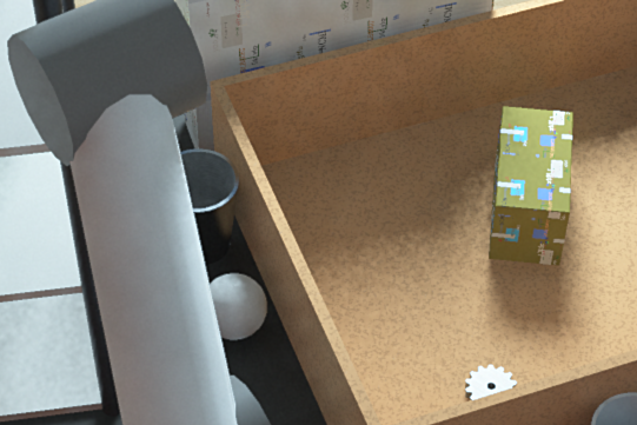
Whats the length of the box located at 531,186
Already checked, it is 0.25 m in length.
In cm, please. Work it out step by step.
Actual size = 25.0 cm (your figure)
No estimate is needed, so the answer is 25.0 cm.
